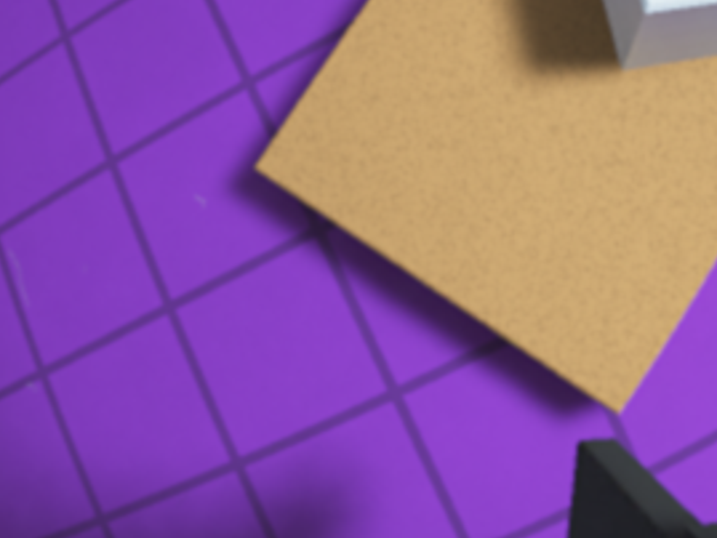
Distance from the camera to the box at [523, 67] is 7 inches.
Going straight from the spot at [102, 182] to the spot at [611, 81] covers 6 inches.
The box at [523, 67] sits 7 inches from the camera.
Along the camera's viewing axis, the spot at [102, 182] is 9 inches out.
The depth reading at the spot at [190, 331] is 8 inches.
